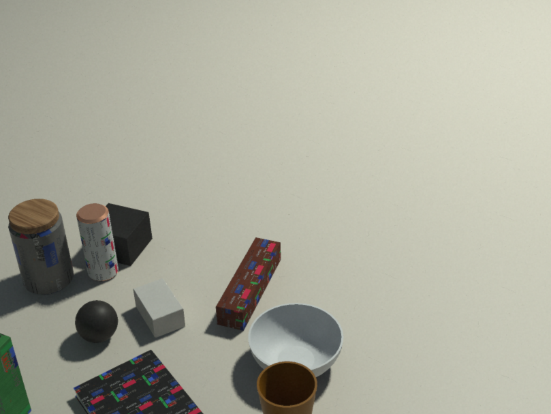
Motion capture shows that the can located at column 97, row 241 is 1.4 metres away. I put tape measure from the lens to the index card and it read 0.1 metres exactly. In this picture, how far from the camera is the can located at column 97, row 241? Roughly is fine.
Using the given value, 1.4 metres.
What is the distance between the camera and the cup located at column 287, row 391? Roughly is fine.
1.2 metres from the camera.
